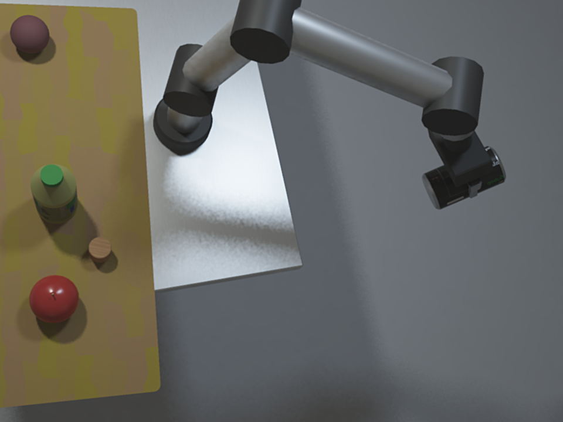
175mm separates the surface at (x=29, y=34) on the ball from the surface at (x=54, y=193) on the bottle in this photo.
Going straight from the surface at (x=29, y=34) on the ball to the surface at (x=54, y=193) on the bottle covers 175mm.
